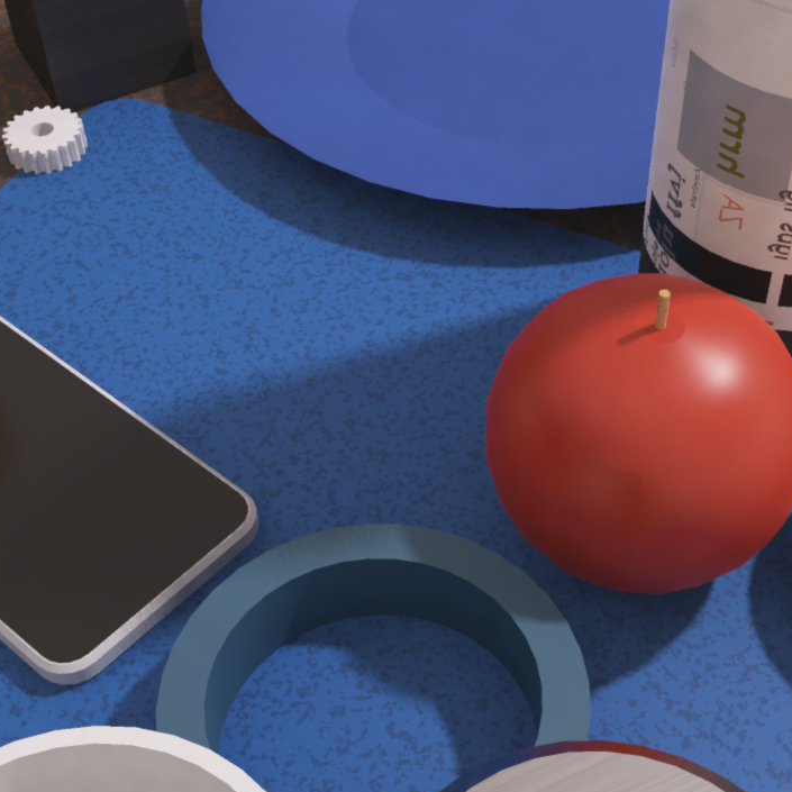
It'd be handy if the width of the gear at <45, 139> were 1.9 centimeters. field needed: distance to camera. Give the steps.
True size ≈ 2.7 cm
Endpoints: (5, 150), (83, 130)
Size in pixels = √((83 − 5)² + (150 − 130)²) = 81 px
Focal length ≈ 1440 px
Depth = focal length × true size / size in pixels = 1440 × 2.7 / 81 = 48.0 cm
